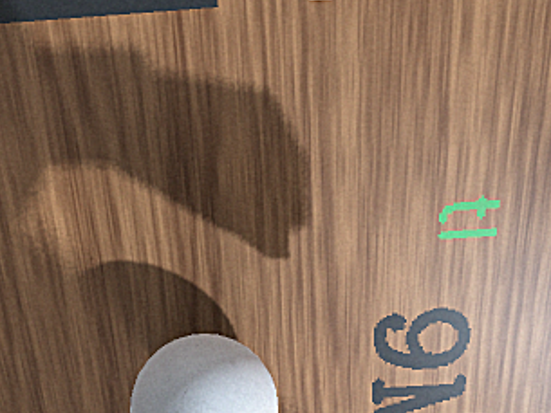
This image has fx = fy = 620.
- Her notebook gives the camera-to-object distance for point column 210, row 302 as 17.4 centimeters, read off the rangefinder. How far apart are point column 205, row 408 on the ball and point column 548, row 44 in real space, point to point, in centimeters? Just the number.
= 12.1
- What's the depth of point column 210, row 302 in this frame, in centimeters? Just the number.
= 17.4
